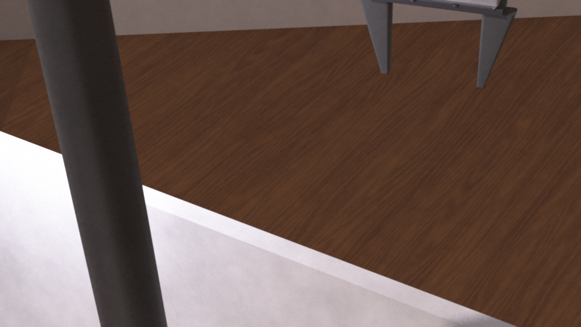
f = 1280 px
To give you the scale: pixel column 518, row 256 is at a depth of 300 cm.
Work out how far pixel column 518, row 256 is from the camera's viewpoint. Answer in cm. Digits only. 300
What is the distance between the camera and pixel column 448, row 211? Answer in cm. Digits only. 314
